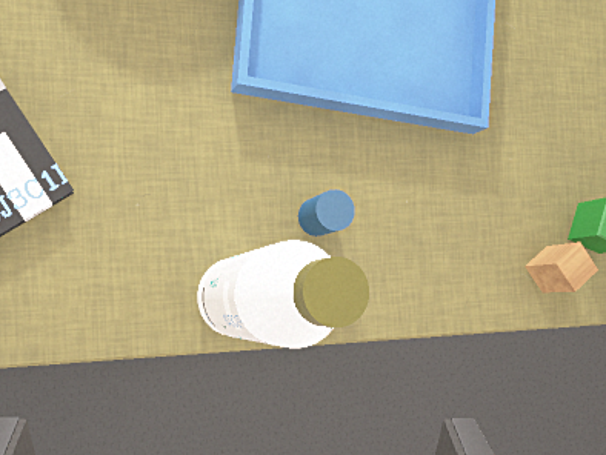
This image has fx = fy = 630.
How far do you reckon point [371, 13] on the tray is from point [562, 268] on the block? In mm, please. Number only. 231
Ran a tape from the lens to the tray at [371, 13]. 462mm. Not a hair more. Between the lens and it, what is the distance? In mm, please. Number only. 462
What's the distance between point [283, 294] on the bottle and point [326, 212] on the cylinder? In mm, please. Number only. 136
